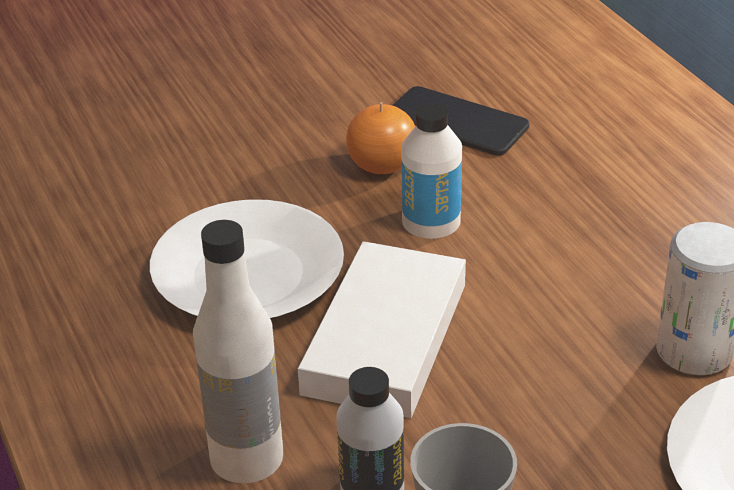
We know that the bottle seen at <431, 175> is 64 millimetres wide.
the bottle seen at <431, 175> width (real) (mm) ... 64
